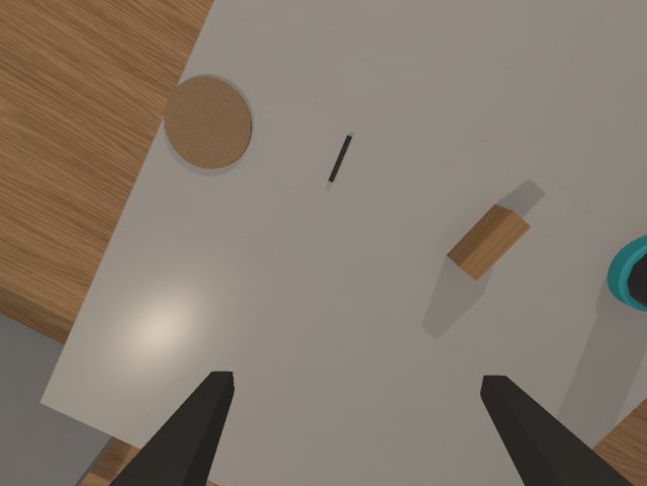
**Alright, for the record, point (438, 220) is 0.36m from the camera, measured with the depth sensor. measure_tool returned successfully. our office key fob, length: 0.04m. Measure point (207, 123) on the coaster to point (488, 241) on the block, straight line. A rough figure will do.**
approx. 0.3m

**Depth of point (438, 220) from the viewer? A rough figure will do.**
0.36m

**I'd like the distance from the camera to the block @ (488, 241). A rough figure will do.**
approx. 0.33m

